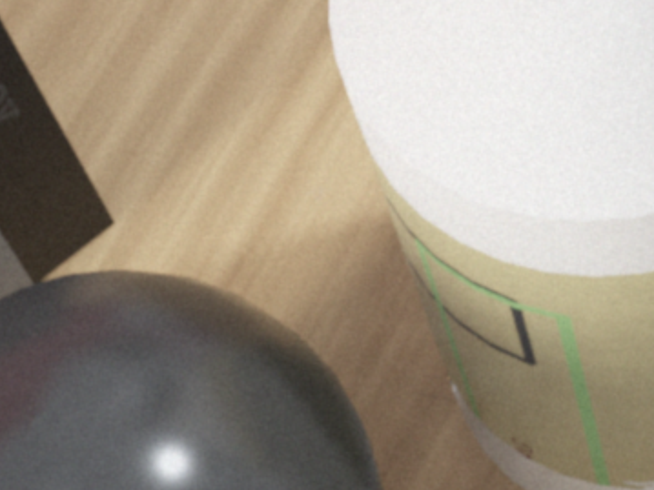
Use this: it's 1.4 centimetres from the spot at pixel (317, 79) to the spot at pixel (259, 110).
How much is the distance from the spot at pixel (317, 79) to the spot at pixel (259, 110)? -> 1.4 centimetres, going by the figure you gave.
